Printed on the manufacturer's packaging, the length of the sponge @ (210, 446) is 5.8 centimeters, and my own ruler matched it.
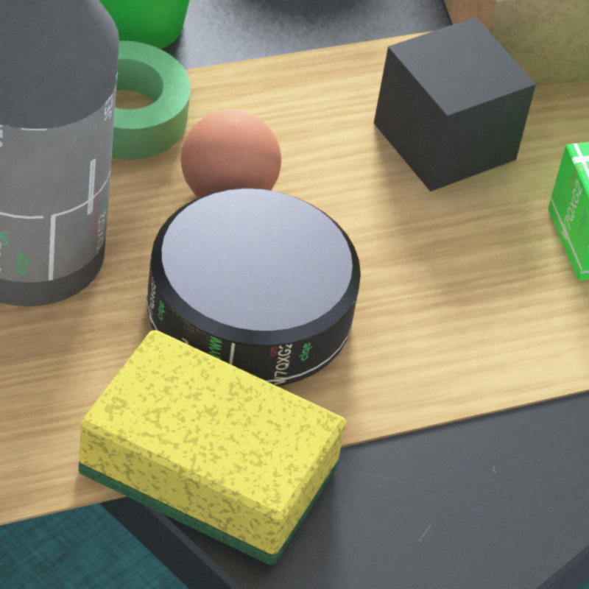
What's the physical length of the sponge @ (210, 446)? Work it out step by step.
Actual size ≈ 5.8 cm (your figure)
So the length is 5.8 cm.
